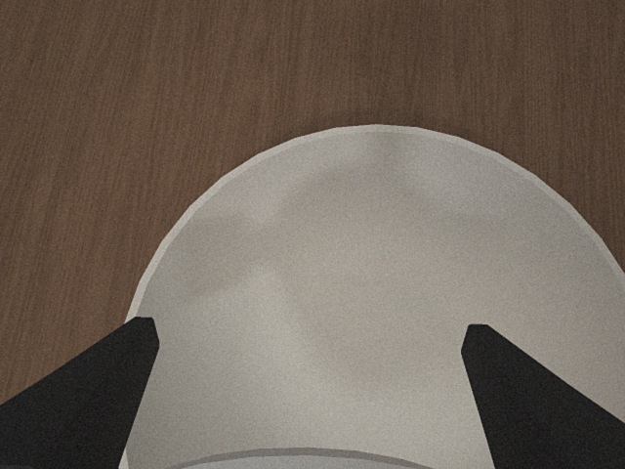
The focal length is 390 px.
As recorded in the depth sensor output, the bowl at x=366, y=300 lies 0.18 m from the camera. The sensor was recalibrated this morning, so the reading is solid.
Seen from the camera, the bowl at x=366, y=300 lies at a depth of 0.18 m.
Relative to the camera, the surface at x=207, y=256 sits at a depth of 0.16 m.
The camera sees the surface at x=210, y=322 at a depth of 0.16 m.
